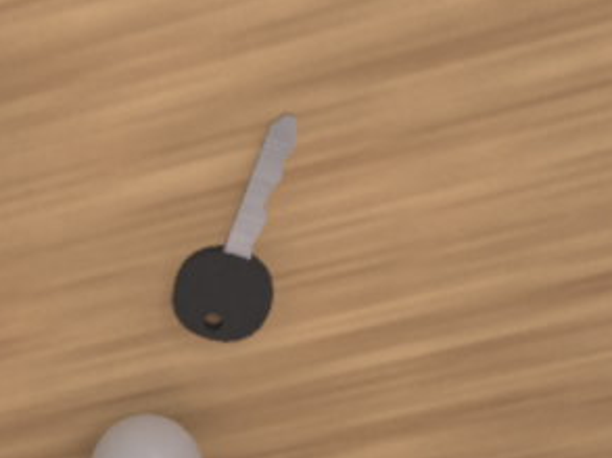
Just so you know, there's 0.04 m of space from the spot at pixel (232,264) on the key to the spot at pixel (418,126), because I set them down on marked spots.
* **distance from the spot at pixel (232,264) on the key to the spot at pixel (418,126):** 0.04 m
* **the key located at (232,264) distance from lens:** 0.2 m
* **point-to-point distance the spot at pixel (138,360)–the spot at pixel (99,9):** 0.07 m
